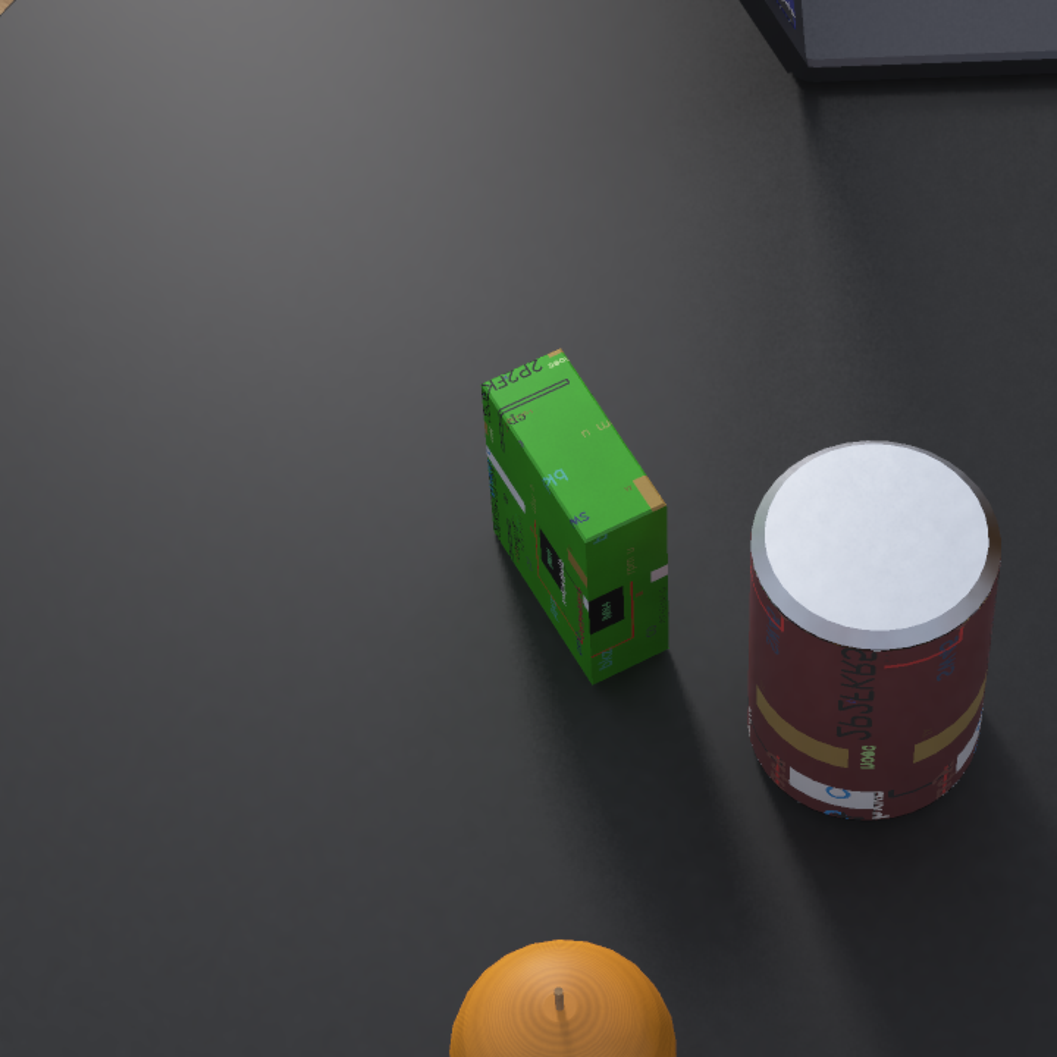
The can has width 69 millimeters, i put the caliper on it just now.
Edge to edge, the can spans 69 millimeters.
